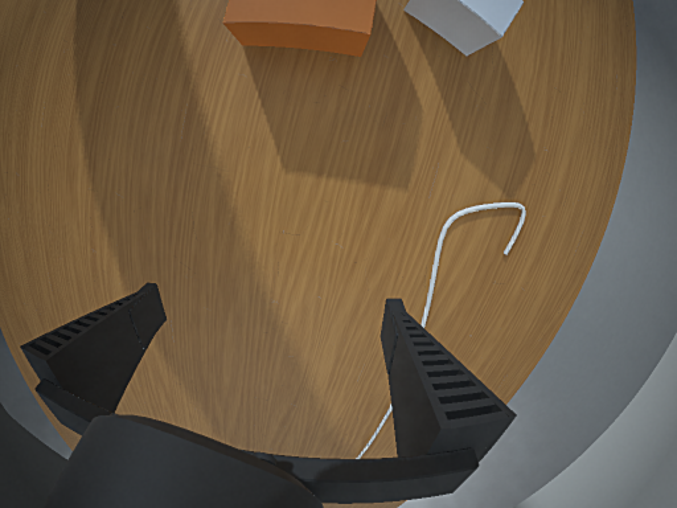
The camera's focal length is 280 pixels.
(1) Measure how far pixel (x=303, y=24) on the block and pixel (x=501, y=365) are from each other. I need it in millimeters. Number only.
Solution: 300
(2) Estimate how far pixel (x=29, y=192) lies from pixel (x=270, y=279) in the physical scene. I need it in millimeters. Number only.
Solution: 249
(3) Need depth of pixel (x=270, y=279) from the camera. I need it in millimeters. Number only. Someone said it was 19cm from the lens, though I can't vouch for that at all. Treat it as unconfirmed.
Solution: 178
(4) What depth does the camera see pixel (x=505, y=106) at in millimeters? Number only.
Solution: 142
